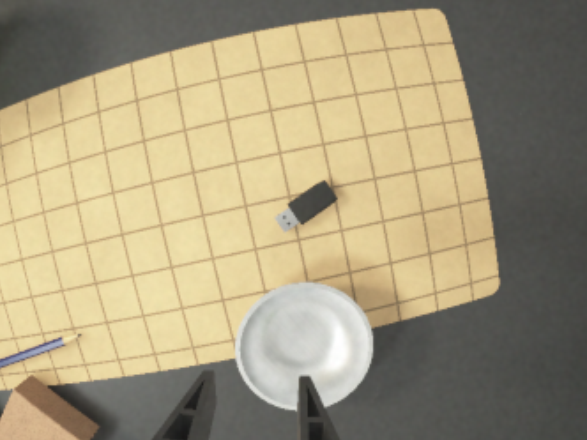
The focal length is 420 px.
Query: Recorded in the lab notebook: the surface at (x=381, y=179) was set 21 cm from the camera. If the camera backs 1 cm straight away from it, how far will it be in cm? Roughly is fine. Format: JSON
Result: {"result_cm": 22}
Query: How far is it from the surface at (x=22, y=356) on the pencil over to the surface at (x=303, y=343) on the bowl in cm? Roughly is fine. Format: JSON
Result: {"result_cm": 16}
